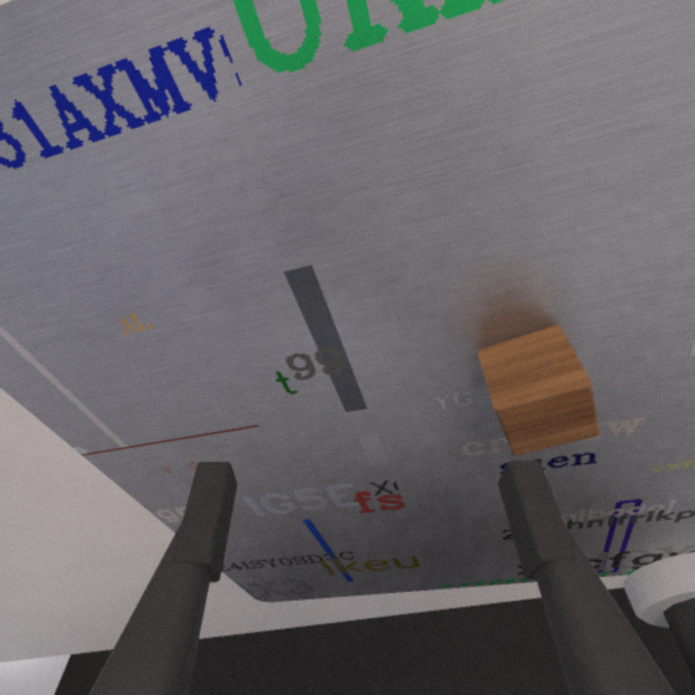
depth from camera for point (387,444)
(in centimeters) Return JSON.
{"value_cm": 20.3}
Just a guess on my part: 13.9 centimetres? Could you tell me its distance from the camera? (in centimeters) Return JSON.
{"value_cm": 20.3}
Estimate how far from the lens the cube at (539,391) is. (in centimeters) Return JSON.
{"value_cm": 13.6}
